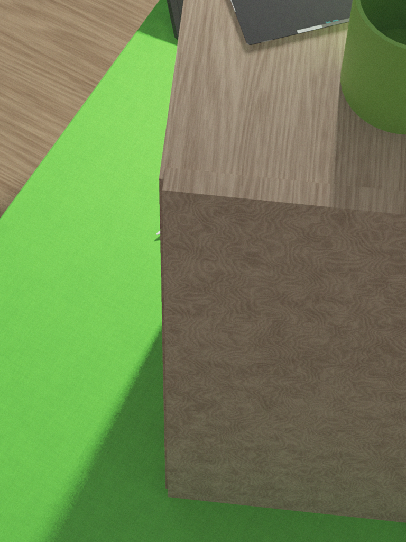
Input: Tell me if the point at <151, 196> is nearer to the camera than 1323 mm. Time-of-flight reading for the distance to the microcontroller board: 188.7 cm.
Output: No
